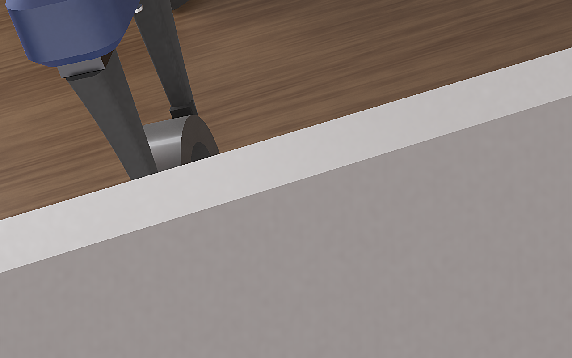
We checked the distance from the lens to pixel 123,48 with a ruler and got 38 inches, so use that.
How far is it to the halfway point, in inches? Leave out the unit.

19

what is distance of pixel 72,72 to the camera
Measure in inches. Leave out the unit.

23

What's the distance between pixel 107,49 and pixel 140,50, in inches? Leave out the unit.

16

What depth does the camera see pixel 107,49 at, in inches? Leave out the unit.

22

